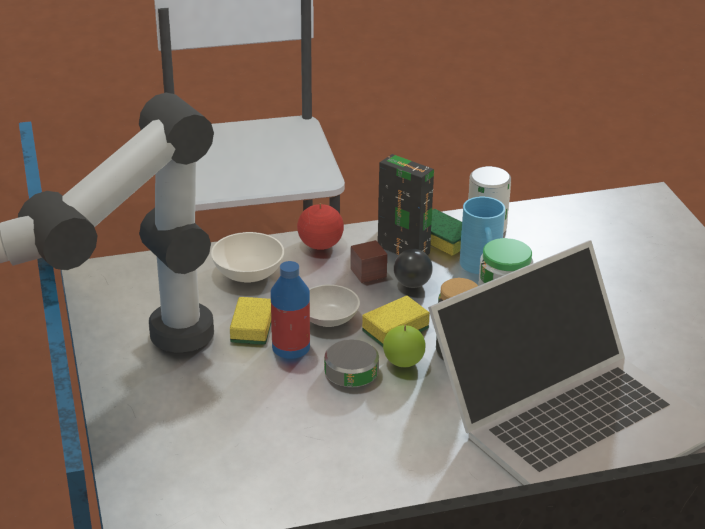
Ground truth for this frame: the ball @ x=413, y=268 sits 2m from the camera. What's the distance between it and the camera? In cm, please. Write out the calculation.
Distance from the camera = 200.0 cm (your figure)
There's nothing to calculate: the depth is 200.0 cm.
